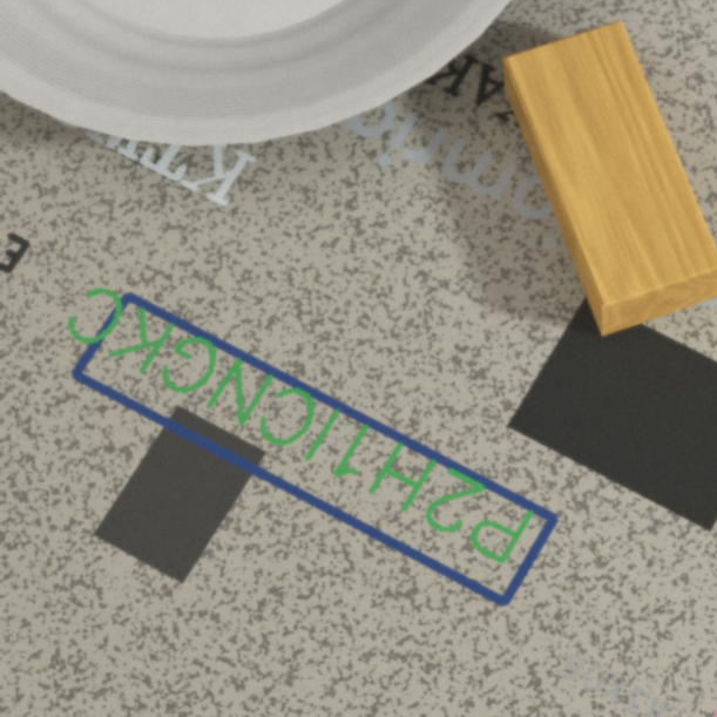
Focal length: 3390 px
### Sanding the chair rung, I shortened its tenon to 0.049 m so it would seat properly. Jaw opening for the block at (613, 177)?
0.027 m

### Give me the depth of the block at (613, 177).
0.67 m

